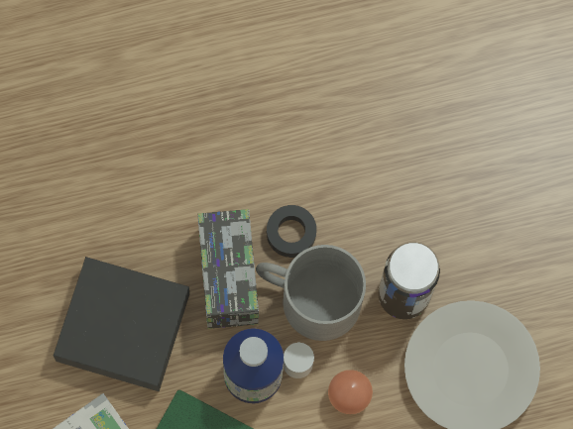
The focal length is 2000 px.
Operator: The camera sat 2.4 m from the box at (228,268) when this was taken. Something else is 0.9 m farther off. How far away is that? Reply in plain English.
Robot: Going by the figure you gave, it's 3.3 m.
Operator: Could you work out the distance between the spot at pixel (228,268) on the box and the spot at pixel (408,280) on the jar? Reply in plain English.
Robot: I get 0.23 m.
